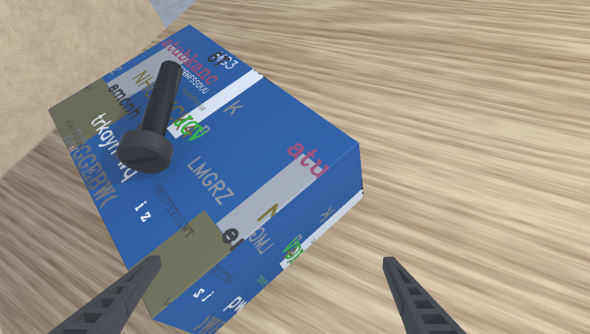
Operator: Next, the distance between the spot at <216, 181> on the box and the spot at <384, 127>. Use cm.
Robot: 15.4 cm
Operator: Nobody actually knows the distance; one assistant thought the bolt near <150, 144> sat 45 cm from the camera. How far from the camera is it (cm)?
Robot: 19.4 cm
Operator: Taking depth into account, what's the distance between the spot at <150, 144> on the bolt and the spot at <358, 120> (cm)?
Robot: 17.3 cm
